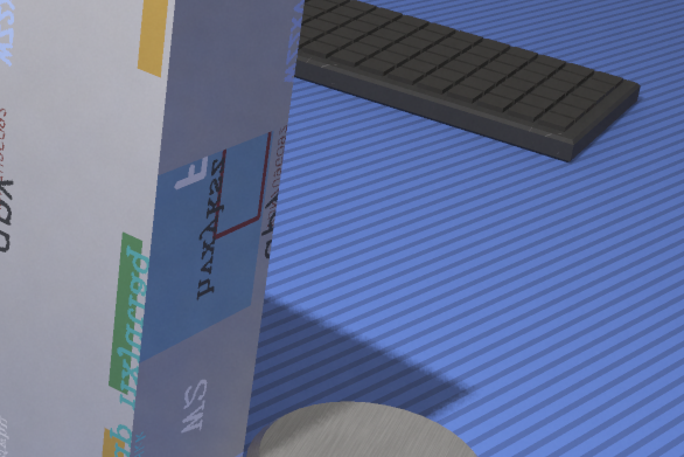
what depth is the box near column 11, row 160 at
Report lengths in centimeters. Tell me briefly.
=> Close to 48 cm.
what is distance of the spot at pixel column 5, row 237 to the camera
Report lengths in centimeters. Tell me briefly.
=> About 49.1 cm from the camera.
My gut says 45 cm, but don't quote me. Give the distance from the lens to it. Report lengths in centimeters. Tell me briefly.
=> 49.1 cm from the camera.
